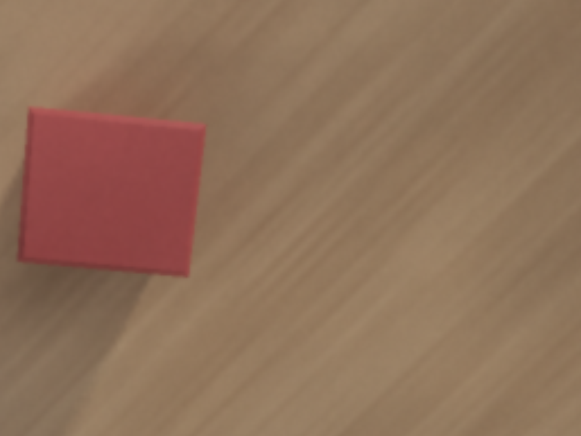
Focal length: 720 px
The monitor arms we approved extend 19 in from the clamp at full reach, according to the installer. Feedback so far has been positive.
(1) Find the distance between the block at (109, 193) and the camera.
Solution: ~5.1 in
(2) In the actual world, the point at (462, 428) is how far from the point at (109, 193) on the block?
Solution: ~4.8 in
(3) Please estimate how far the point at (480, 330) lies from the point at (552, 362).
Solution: ~0.8 in
